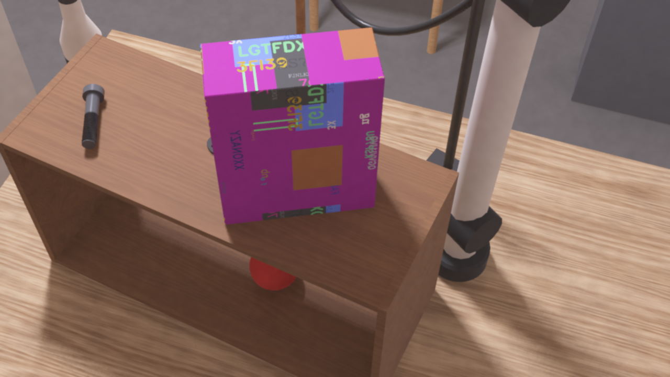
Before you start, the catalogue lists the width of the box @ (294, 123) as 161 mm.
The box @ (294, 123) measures 161 mm across.
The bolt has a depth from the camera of 990 mm.
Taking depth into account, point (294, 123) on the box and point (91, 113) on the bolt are 302 mm apart.
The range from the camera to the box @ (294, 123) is 809 mm.
